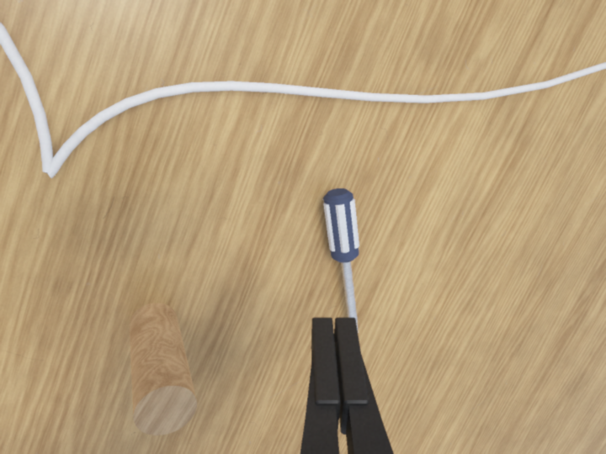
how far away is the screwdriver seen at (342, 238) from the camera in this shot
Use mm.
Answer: The depth of the screwdriver seen at (342, 238) is 258 millimetres.
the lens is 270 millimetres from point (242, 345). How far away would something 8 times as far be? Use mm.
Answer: Going by the figure you gave, it's 2160 millimetres.
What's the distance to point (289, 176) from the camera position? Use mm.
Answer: The z-distance from the camera to point (289, 176) is 241 millimetres.
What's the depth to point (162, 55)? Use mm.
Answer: Measured from the camera, point (162, 55) is 194 millimetres away.
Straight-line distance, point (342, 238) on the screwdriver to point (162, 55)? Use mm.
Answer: The Euclidean distance from point (342, 238) on the screwdriver to point (162, 55) measures 139 millimetres.
